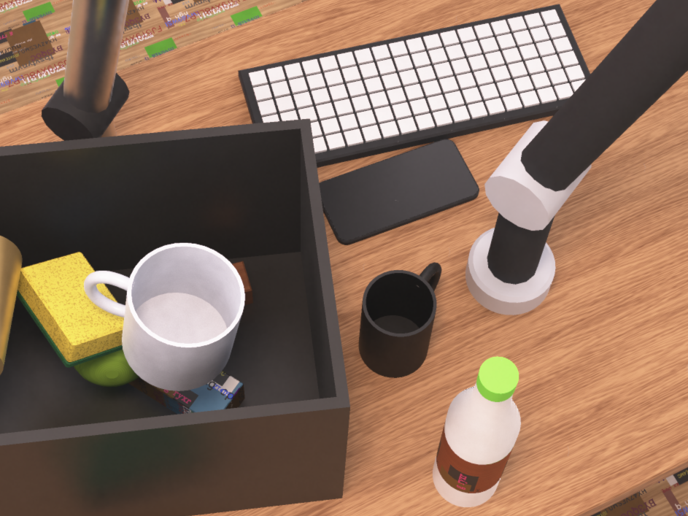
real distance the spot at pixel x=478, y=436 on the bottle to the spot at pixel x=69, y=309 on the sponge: 349 mm.
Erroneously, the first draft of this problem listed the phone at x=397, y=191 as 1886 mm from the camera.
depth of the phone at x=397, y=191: 1328 mm.
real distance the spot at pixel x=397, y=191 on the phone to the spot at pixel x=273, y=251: 140 mm.
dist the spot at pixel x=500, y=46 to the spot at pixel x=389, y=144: 172 mm.
